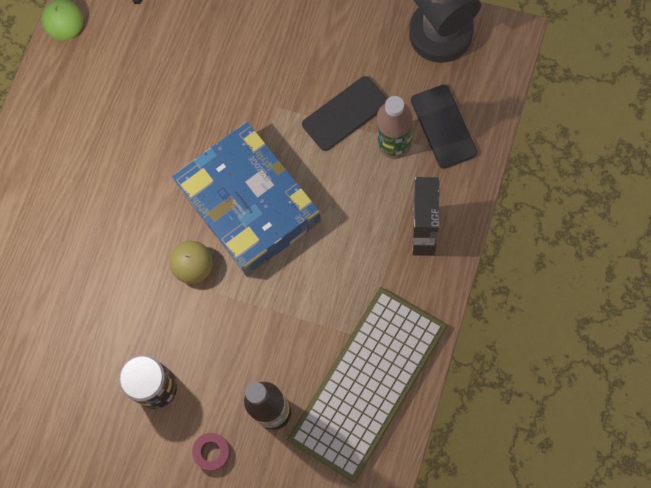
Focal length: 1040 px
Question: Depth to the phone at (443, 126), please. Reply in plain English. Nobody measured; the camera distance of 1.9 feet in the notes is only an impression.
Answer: Estimated at 6 feet.

